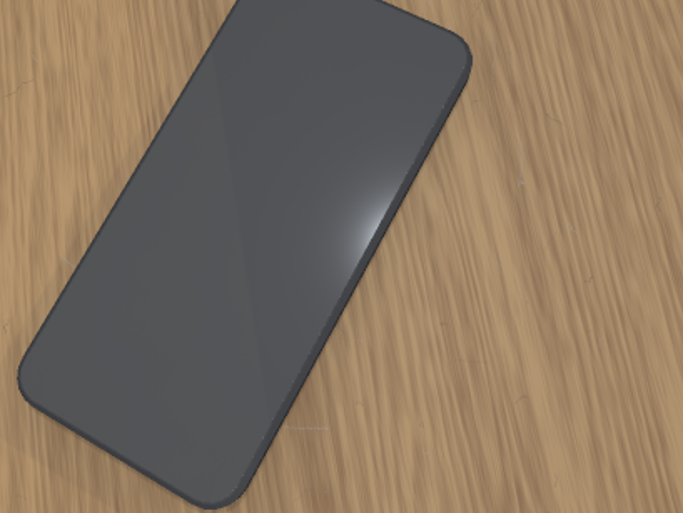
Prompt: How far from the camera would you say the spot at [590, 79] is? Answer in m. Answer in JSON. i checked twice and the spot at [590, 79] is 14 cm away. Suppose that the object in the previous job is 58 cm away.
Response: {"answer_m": 0.14}

